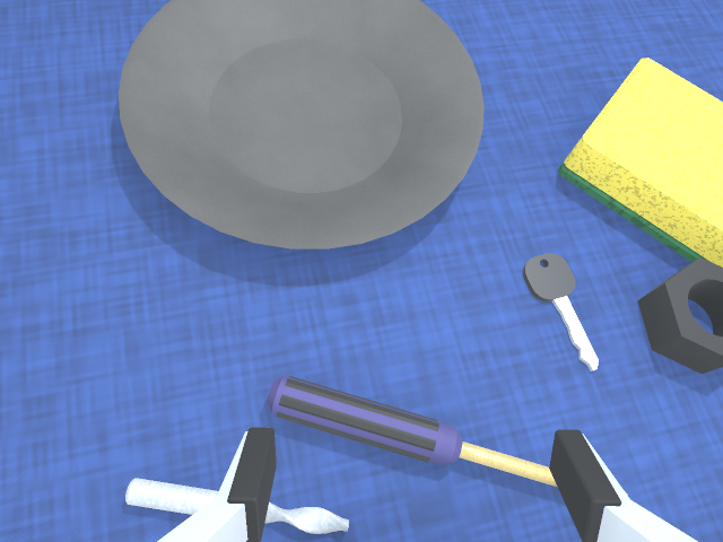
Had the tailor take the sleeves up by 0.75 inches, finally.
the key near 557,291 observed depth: 9 inches
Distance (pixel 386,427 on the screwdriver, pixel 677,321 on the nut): 5 inches
